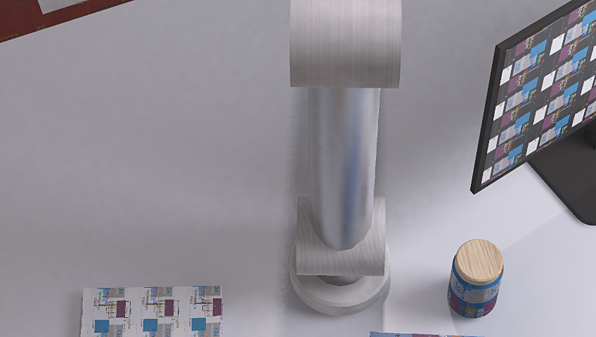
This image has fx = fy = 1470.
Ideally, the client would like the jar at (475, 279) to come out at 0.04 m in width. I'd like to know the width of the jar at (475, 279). 0.06 m
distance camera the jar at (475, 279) 1.79 m
